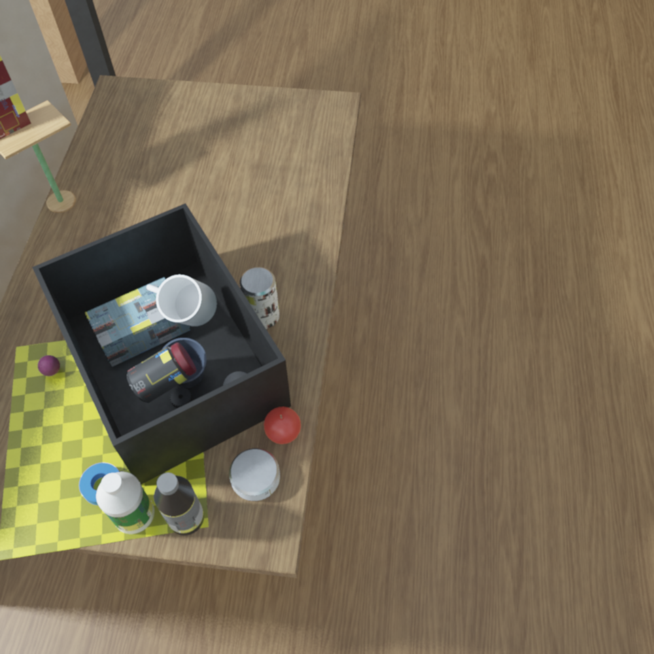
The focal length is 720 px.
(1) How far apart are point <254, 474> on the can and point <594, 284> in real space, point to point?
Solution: 141.4 cm
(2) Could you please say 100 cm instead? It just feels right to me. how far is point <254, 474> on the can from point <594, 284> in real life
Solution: 141.4 cm
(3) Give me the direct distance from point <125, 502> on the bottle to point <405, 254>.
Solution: 138.5 cm
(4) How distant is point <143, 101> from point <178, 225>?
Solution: 55.9 cm
